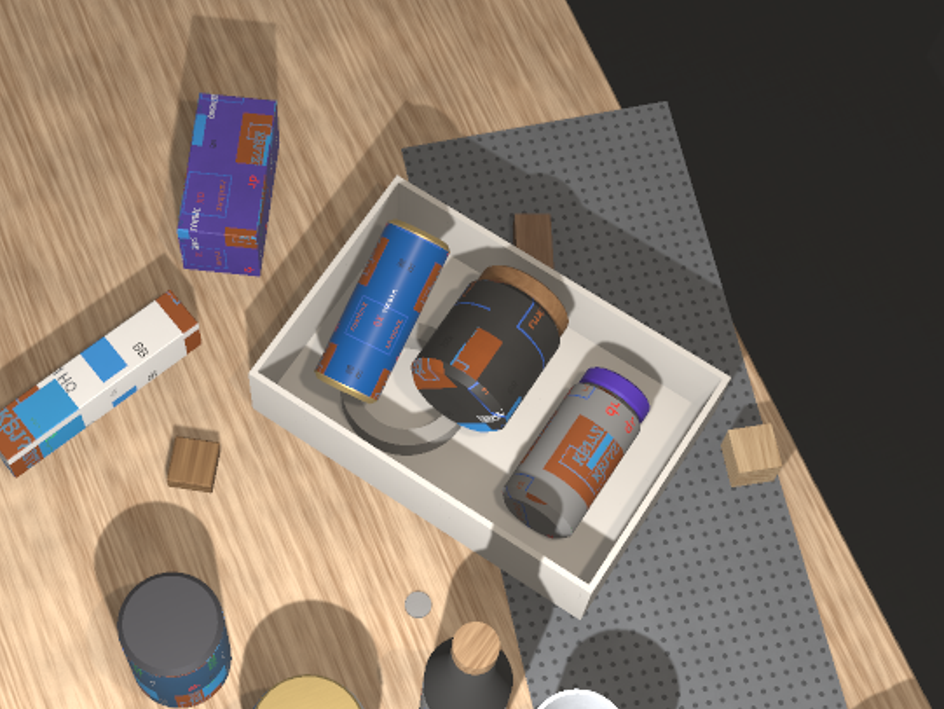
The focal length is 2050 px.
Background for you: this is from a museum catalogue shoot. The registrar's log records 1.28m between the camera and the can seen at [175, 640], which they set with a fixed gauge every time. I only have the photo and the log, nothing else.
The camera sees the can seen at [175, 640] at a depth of 1.28m.
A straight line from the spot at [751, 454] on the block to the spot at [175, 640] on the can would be 0.41m long.
